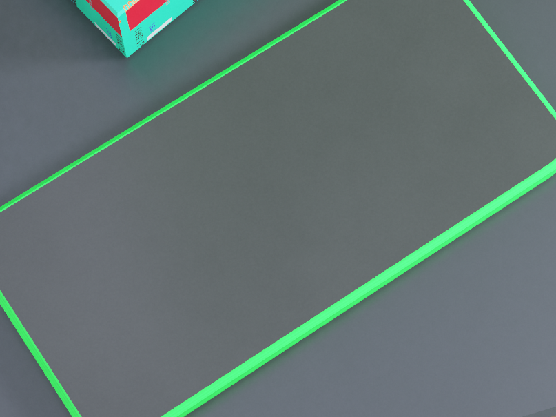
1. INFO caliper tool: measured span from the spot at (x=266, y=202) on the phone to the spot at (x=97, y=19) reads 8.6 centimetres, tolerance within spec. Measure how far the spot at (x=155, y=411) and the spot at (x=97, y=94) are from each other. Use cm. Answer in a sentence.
I get 11.3 centimetres.
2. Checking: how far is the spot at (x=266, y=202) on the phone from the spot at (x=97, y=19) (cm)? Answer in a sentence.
It comes to 8.6 centimetres.
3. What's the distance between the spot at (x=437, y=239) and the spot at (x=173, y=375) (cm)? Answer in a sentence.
I get 9.5 centimetres.
